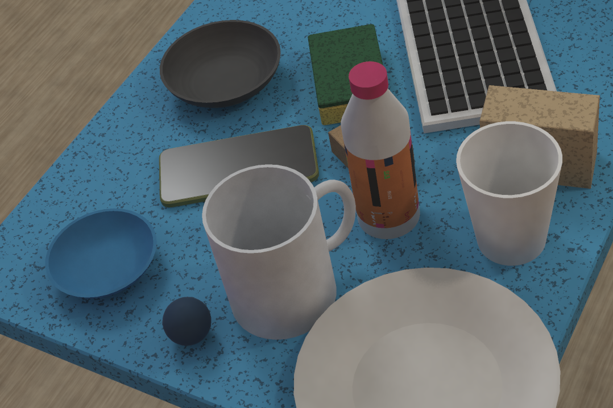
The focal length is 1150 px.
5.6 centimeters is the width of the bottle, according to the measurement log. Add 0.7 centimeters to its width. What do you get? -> 6.3 centimeters
